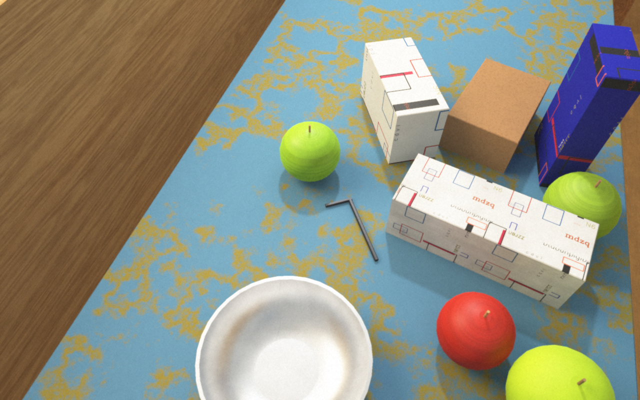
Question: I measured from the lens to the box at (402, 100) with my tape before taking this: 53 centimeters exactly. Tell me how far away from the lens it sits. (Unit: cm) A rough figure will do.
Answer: It's 53 centimeters.

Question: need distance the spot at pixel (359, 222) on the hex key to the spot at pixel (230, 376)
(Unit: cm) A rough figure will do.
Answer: It comes to 21 centimeters.

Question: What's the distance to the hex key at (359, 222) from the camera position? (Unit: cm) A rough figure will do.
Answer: 53 centimeters from the camera.

